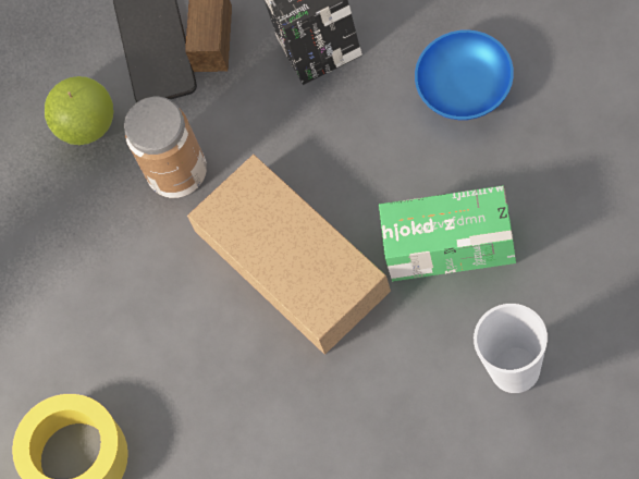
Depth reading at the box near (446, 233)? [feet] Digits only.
7.2
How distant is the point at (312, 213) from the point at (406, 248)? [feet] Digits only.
0.4
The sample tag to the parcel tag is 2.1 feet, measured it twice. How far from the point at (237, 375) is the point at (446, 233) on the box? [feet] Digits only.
0.9
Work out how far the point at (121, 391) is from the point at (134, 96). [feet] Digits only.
1.1
